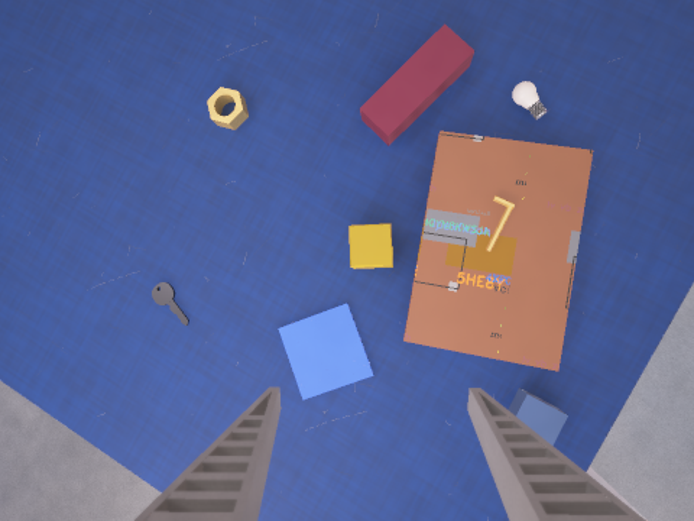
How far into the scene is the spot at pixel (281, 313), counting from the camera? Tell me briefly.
Approximately 405 millimetres.
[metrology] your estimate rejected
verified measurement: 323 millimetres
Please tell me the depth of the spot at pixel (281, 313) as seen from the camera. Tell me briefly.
323 millimetres, going by the figure you gave.
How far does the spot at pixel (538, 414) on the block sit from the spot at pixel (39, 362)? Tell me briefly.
I get 375 millimetres.
